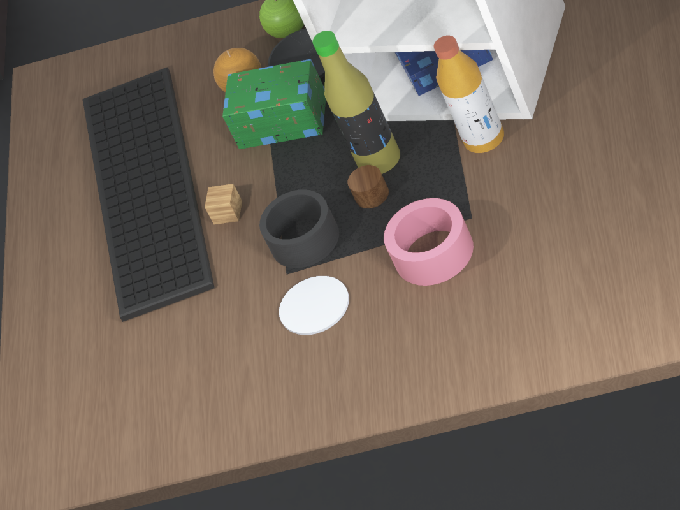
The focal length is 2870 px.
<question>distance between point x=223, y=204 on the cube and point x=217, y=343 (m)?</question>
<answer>0.21</answer>
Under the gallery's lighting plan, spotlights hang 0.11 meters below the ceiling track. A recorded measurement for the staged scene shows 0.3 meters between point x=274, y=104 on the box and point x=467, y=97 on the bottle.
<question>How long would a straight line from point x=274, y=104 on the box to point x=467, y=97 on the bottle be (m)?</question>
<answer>0.3</answer>
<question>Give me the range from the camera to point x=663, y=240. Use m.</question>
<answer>3.6</answer>
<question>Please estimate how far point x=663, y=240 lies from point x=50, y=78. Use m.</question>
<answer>1.04</answer>
